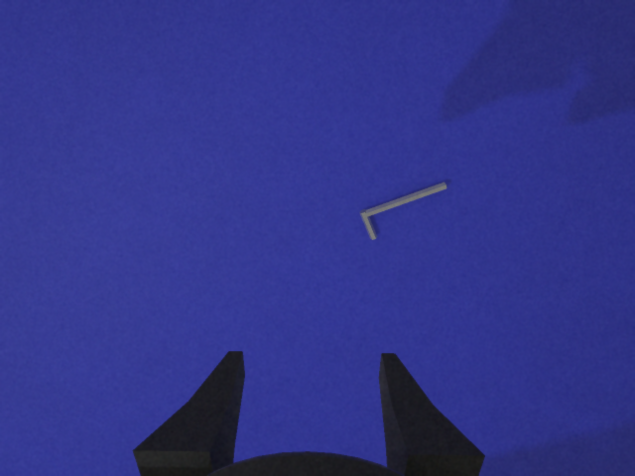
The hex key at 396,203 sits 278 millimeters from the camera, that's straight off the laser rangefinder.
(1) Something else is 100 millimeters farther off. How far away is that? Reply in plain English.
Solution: Going by the figure you gave, it's 378 millimeters.
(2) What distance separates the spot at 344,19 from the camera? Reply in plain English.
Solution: That's 232 millimeters.
